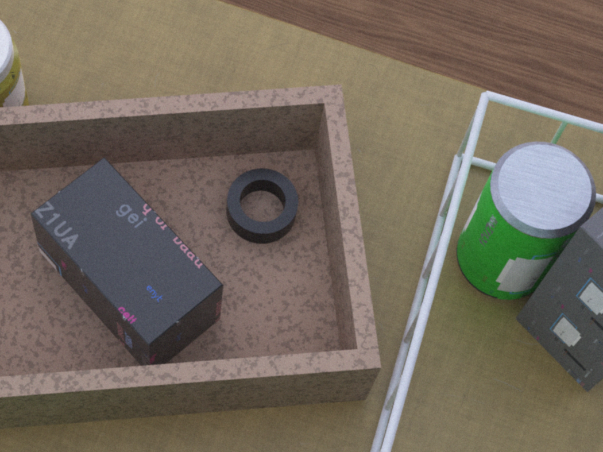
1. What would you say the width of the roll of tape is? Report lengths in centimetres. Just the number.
4.9
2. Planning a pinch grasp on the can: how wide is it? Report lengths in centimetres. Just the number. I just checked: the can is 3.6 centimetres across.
3.6
